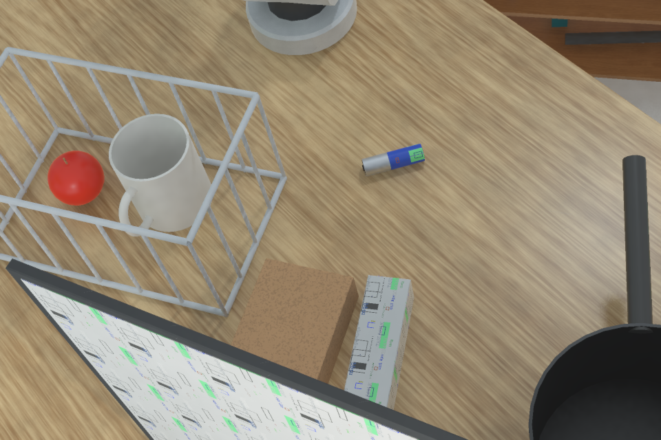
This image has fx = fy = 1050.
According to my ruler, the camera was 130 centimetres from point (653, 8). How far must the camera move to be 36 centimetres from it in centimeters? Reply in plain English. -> Going by the figure you gave, it's 94 centimetres.
